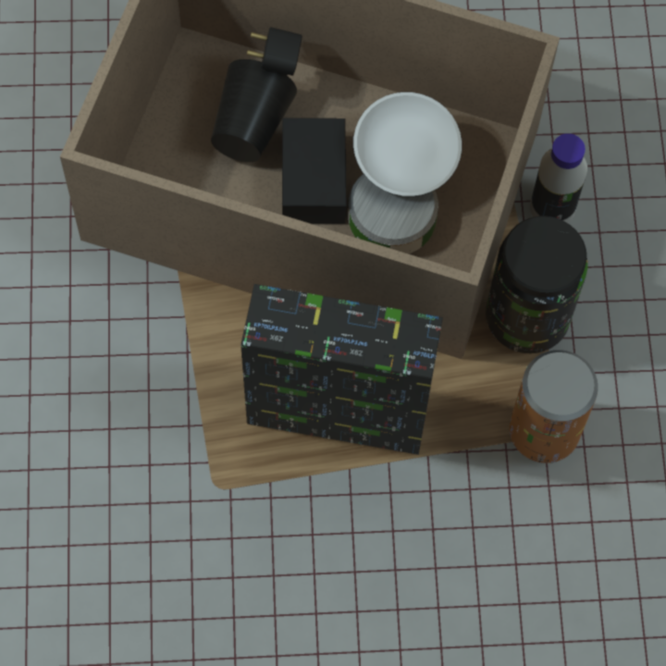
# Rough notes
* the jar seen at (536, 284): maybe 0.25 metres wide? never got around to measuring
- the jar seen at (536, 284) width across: 0.08 metres.
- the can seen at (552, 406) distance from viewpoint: 1.64 metres.
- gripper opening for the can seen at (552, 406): 0.06 metres.
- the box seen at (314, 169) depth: 1.81 metres.
